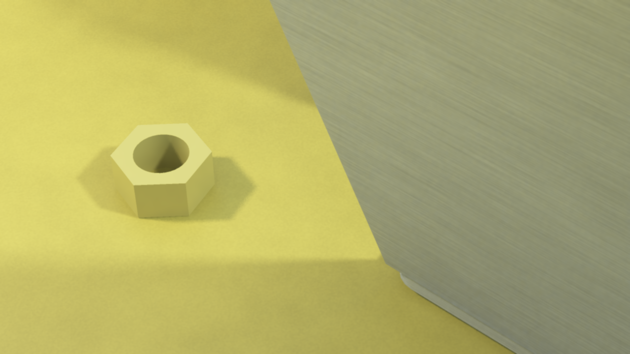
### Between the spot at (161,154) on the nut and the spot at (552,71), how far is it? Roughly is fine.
~0.21 meters

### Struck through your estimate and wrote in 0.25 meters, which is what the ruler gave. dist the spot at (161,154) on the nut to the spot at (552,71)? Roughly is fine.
0.25 meters

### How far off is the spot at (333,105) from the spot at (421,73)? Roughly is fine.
~0.06 meters

